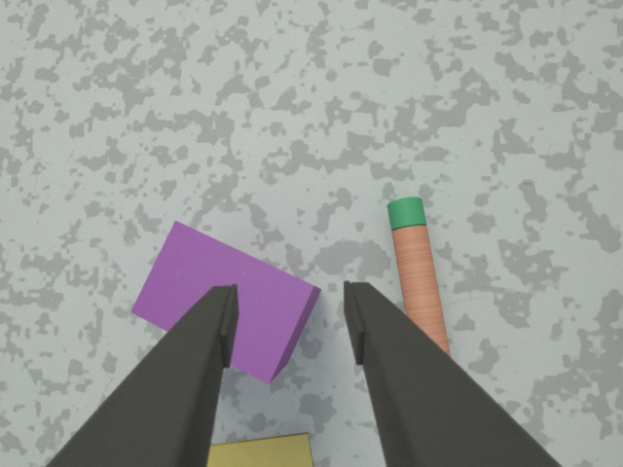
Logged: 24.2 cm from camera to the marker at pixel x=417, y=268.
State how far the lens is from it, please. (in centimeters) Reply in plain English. Based on your figure, 24.2 cm.
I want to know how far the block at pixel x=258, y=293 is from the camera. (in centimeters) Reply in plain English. Depth: 19.8 cm.
